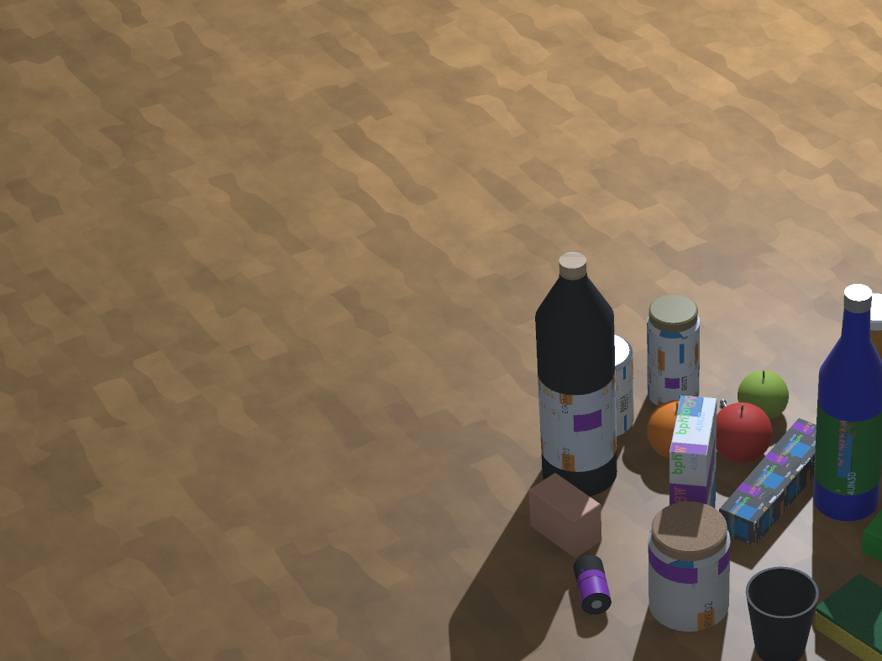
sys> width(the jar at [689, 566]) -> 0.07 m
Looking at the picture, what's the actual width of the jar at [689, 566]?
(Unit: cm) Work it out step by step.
True size ≈ 7.0 cm (as stated)
There's nothing to calculate: the width is 7.0 cm.
